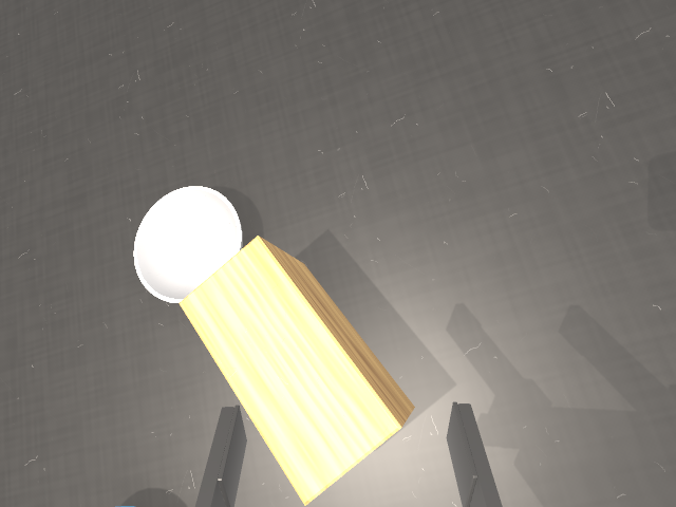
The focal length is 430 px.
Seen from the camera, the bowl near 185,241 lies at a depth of 35cm.
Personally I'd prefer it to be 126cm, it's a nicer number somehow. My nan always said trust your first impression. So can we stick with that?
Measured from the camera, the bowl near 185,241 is 35cm away.
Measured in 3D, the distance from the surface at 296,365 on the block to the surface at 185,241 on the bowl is 18cm.
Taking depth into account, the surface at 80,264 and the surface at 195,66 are 20cm apart.
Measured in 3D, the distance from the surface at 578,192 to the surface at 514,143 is 5cm.
